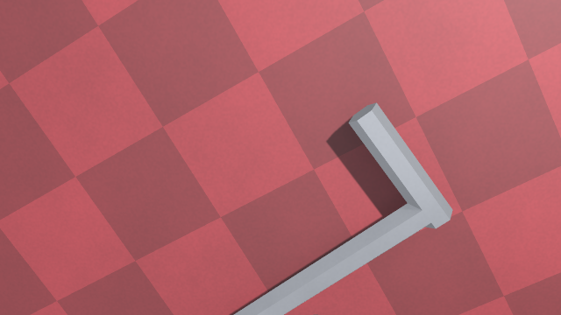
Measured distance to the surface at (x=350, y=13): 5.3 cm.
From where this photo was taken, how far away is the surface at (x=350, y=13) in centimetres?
5.3 cm.
